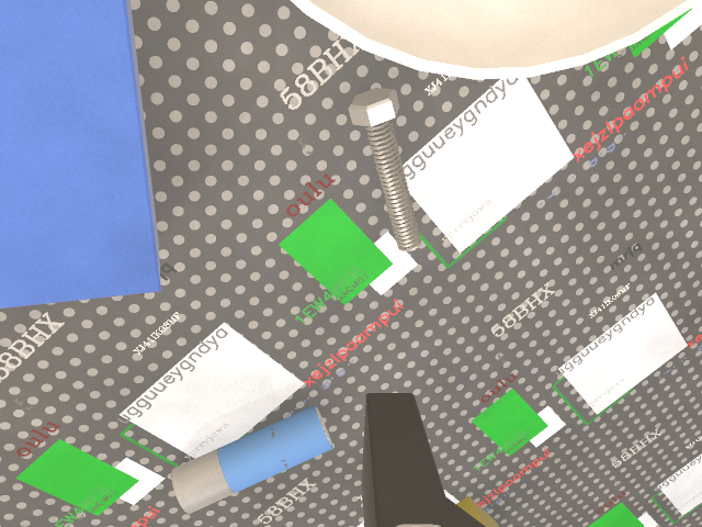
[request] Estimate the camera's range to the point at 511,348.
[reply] Close to 31cm.
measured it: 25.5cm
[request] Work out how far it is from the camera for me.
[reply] Depth: 25.5cm.
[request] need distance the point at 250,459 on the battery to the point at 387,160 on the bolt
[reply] 11.7cm
